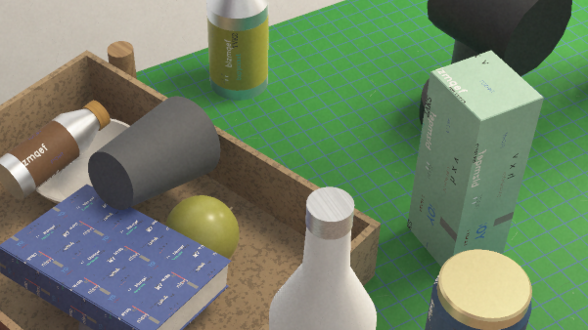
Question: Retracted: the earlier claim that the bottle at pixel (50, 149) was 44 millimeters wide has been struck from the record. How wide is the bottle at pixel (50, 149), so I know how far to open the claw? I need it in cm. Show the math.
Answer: Depth ≈ 99.4 cm
Endpoints: (40, 128), (67, 164)
Span in the image = √((67 - 40)² + (164 - 128)²) = 45 px
Focal length ≈ 990 px
True span = depth · span in the image / focal length = 99.4 · 45 / 990 = 4.5 cm
